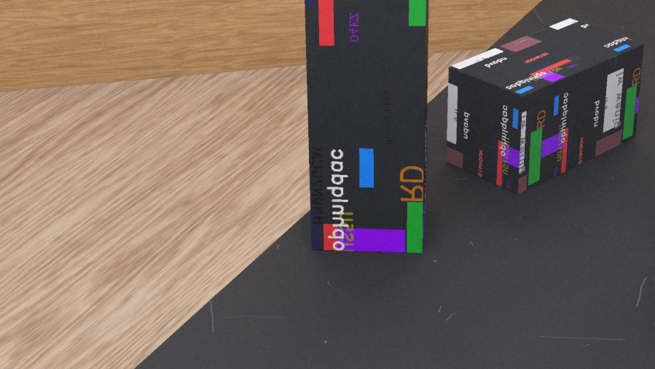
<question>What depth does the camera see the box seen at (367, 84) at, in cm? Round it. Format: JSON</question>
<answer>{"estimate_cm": 86}</answer>
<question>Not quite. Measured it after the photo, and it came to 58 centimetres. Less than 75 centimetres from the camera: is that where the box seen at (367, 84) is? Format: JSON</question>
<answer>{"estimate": true}</answer>
